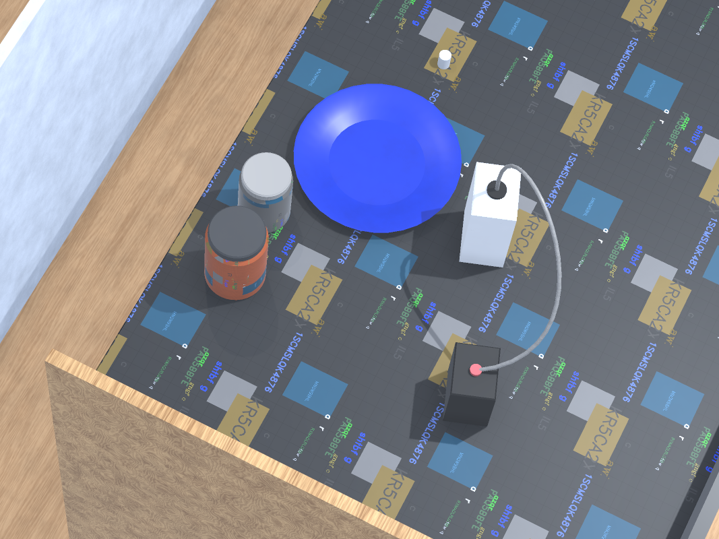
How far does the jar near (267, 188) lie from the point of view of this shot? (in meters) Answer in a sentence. The depth is 3.3 meters.
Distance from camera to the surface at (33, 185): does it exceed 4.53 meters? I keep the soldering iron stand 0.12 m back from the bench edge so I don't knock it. No
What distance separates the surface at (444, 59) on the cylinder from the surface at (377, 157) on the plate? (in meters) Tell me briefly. 0.19 meters
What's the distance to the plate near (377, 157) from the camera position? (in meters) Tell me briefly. Depth: 3.46 meters.
